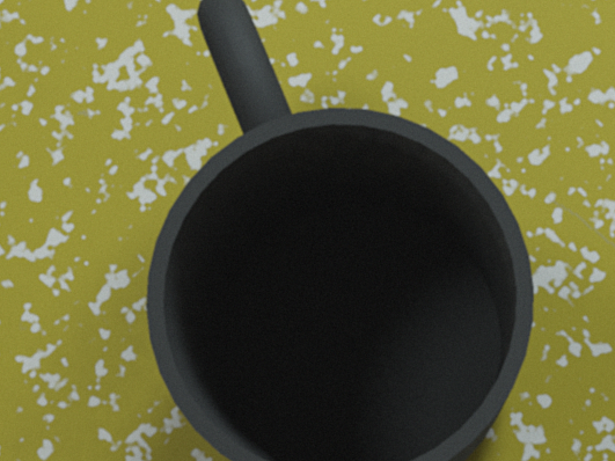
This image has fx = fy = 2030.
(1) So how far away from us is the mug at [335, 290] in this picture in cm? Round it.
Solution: Looks like 44 cm.
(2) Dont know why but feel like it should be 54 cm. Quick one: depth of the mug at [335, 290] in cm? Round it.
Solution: I'd estimate 44 cm.
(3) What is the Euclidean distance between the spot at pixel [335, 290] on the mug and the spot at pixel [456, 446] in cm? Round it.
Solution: Approximately 10 cm.
